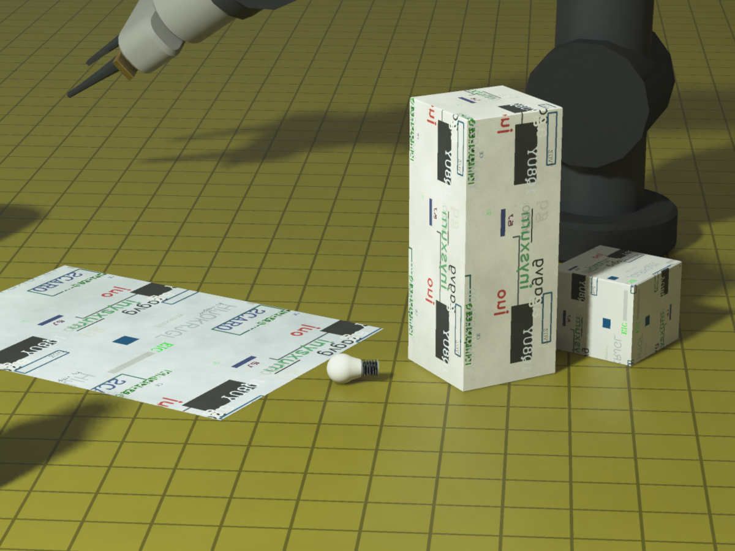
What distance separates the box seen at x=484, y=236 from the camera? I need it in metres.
1.43
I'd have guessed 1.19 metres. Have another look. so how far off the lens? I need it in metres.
1.43
